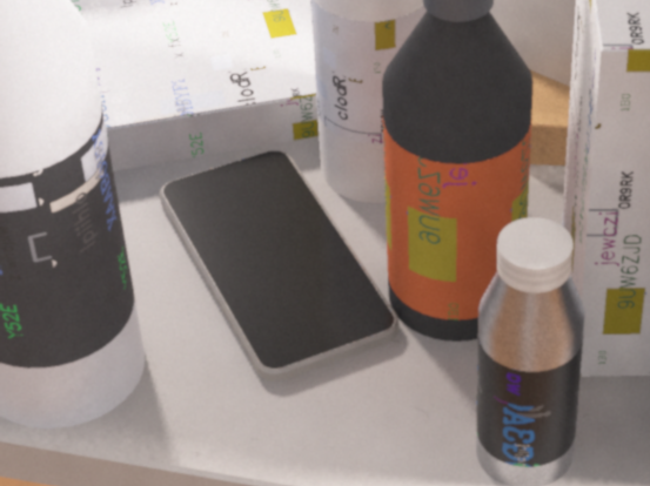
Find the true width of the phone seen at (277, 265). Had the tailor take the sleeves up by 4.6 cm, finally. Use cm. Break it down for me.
Distance: about 85.7 cm
Endpoints: (215, 298), (338, 228)
Span in the image = sqrt((338 - 215)^2 + (298 - 228)^2) = 142 px
Focal length: about 1750 px
Real span = distance * span in the image / focal length = 85.7 * 142 / 1750 = 7.0 cm
